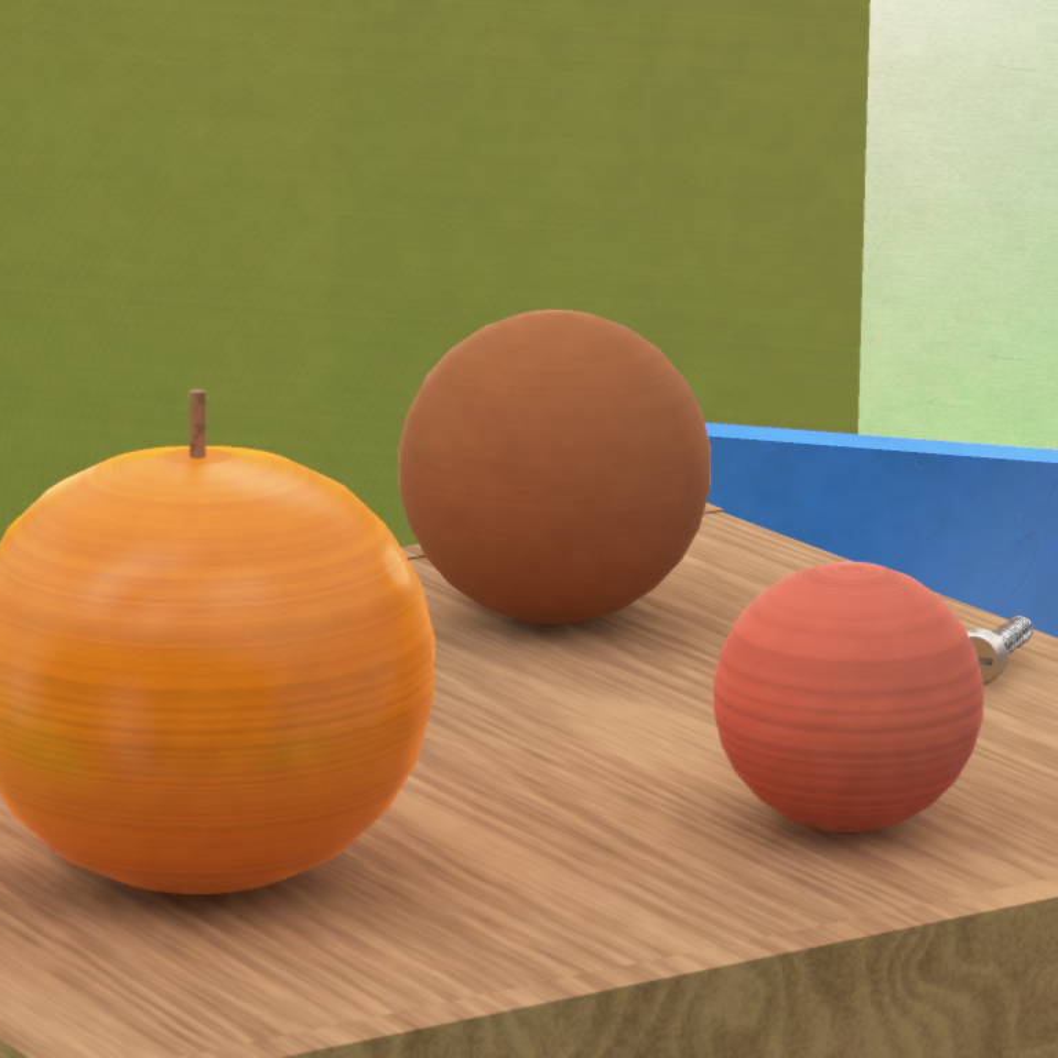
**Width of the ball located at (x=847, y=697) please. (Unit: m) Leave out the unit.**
0.042

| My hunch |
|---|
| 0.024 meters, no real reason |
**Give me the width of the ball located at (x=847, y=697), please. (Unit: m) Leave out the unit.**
0.042

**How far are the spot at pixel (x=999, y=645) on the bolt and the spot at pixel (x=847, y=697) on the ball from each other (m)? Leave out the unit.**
0.108

